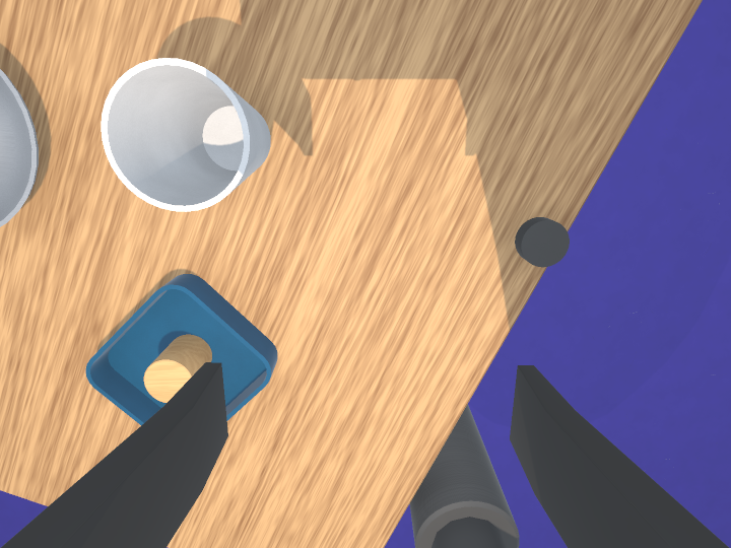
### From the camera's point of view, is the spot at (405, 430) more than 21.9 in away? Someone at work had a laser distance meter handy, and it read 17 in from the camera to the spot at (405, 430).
No

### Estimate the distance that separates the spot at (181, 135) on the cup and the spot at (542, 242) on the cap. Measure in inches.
Straight line: 11 in.

